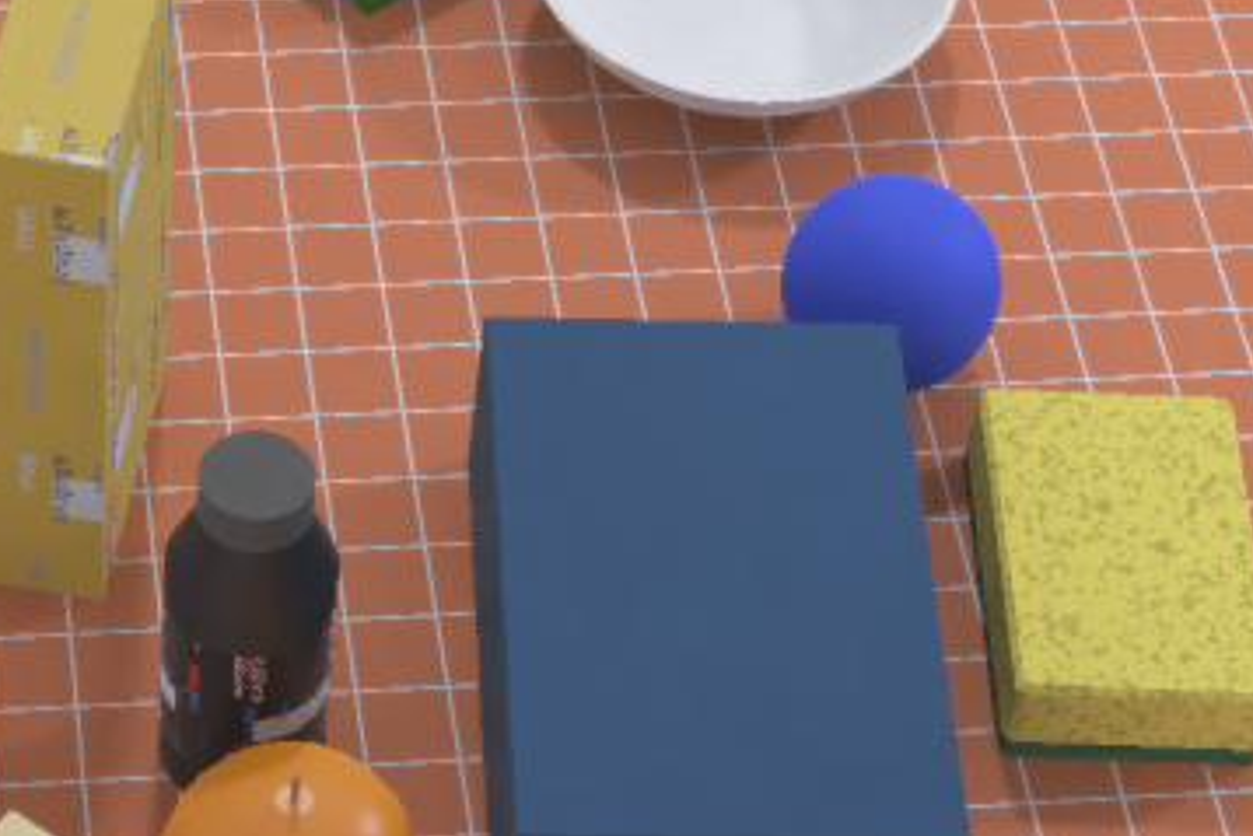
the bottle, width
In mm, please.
44 mm.
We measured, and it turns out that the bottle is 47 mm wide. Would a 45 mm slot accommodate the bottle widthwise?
Nope.
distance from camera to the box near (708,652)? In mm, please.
1136 mm.
